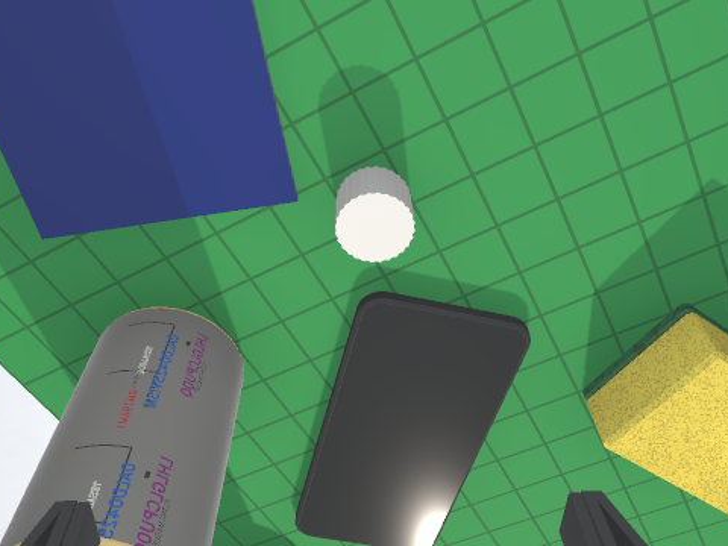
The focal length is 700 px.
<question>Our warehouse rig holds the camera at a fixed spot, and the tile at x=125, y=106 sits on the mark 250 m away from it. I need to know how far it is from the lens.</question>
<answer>That 250 m doesn't fit this picture. I'd estimate 250 mm.</answer>
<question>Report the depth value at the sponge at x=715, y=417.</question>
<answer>293 mm.</answer>
